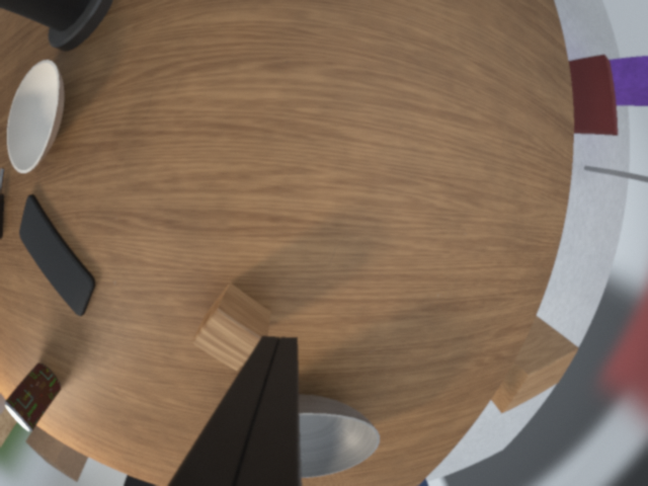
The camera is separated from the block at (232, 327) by 164 millimeters.
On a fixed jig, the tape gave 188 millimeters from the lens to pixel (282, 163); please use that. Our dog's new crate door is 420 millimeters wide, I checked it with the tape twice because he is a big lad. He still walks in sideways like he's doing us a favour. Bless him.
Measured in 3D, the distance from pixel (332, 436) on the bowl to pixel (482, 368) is 246 millimeters.
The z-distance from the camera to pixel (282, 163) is 188 millimeters.
